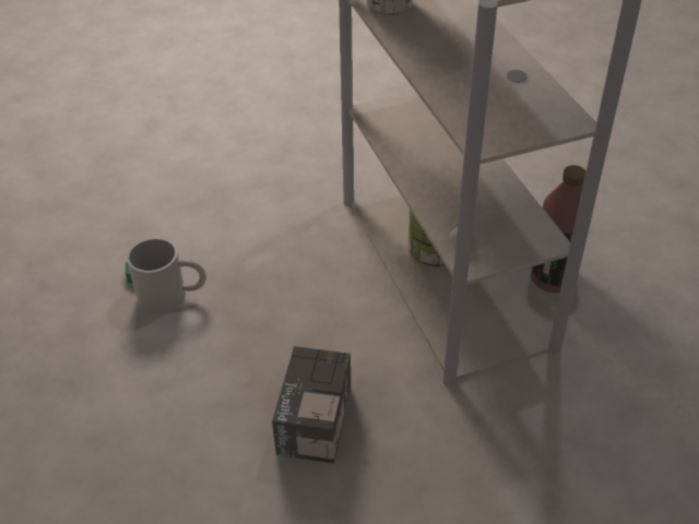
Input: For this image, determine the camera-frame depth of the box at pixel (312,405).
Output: About 1092 millimetres
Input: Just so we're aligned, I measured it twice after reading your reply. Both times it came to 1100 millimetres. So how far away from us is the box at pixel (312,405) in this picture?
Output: 1100 millimetres
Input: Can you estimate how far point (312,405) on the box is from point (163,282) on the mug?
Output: About 312 millimetres
